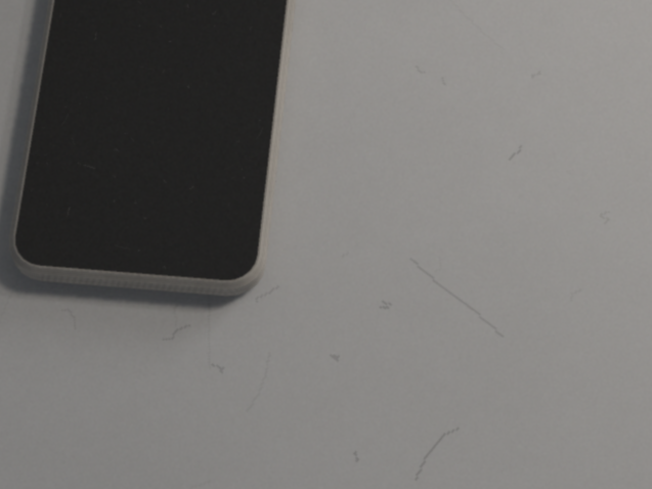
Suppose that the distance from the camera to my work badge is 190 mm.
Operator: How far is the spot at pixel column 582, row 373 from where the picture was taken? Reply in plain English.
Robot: 577 mm or so.
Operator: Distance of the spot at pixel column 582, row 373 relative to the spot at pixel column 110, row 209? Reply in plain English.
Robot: ~136 mm
